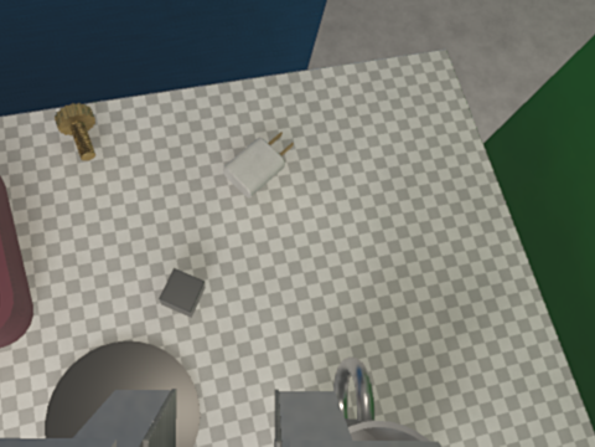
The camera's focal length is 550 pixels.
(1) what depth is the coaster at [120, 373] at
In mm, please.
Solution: 375
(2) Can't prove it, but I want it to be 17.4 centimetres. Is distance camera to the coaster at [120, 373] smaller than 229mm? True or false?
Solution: False.
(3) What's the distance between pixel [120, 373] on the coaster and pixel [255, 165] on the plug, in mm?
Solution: 180
